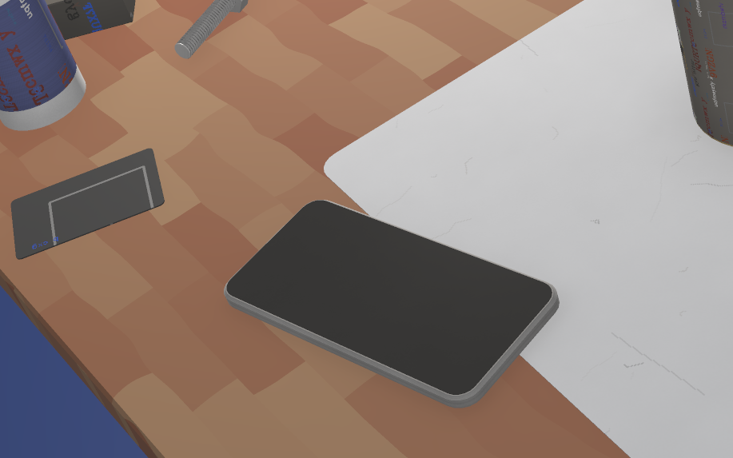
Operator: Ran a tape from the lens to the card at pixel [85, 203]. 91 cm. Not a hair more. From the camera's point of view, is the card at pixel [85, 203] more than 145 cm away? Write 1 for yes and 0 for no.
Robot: 0
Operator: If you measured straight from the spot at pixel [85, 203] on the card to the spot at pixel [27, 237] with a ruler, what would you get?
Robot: 3.8 cm
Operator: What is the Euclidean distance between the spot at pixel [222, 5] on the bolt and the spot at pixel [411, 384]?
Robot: 35.9 cm
